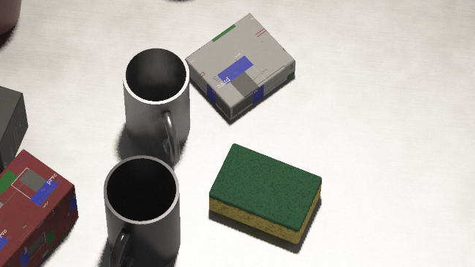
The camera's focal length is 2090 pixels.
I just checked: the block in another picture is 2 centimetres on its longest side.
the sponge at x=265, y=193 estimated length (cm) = 10
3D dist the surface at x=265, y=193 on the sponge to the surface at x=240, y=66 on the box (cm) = 15
